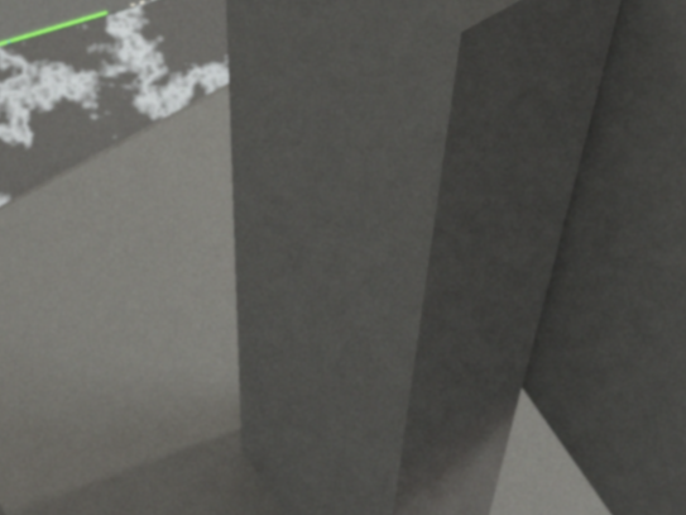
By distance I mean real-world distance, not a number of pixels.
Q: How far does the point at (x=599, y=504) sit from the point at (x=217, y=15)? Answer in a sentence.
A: The Euclidean distance from the point at (x=217, y=15) to the point at (x=599, y=504) measures 15.8 centimetres.
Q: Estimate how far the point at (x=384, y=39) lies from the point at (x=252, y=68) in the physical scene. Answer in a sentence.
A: Measured in 3D, the distance from the point at (x=252, y=68) to the point at (x=384, y=39) is 6.7 centimetres.
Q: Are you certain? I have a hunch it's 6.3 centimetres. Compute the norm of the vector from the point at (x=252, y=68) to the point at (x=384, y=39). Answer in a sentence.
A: The direct distance between the point at (x=252, y=68) and the point at (x=384, y=39) works out to 6.7 centimetres.
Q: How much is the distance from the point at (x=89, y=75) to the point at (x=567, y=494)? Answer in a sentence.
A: A straight line from the point at (x=89, y=75) to the point at (x=567, y=494) would be 15.8 centimetres long.
